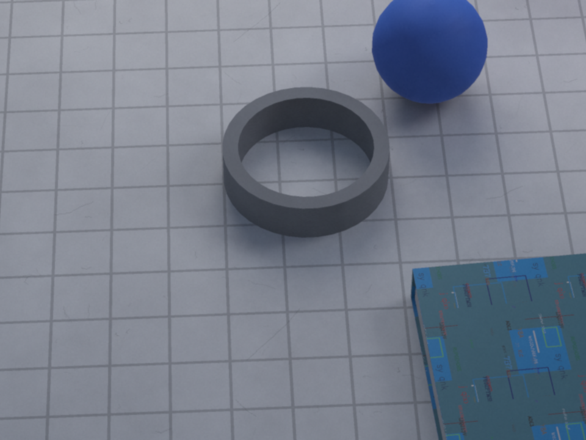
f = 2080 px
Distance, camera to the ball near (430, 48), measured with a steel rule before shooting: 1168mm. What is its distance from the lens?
1168mm
